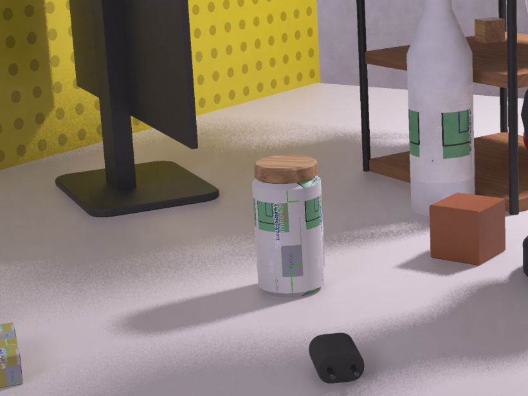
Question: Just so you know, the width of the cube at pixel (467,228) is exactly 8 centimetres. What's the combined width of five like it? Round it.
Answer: 40 centimetres

